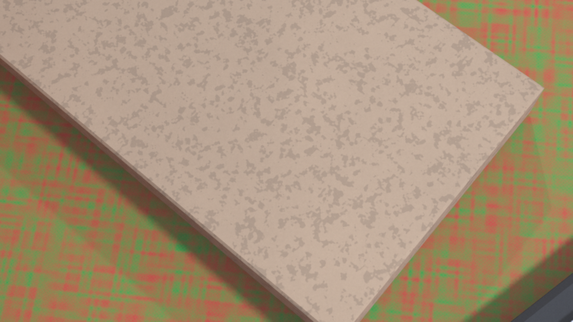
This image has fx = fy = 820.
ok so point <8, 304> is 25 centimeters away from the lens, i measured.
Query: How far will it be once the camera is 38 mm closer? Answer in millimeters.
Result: 212
